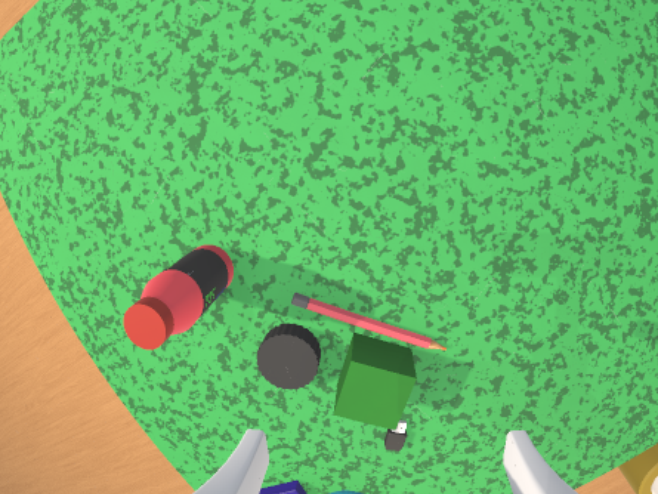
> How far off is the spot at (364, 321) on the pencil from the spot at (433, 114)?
Around 175 mm.
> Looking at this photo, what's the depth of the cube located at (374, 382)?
Around 333 mm.
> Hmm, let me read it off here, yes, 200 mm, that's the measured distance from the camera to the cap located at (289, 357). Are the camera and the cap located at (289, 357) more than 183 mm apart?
Yes.
